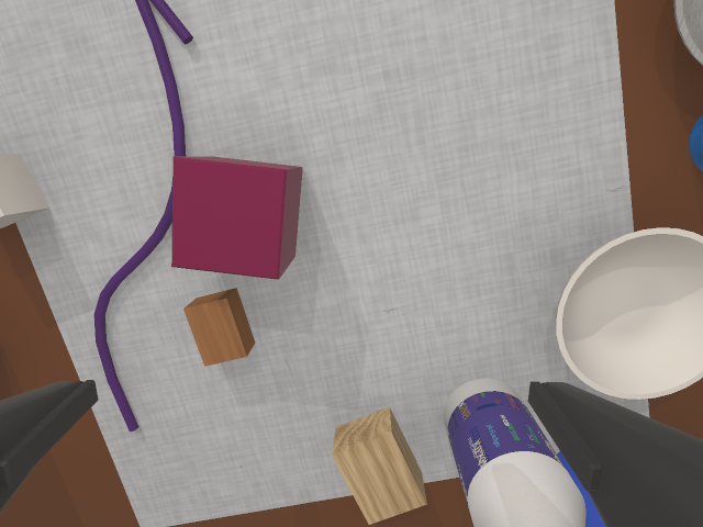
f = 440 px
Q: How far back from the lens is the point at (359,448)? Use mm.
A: 250 mm
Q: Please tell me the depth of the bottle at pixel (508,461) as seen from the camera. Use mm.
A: 197 mm
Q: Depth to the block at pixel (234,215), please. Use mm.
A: 197 mm
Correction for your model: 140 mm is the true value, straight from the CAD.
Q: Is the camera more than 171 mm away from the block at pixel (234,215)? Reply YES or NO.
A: NO
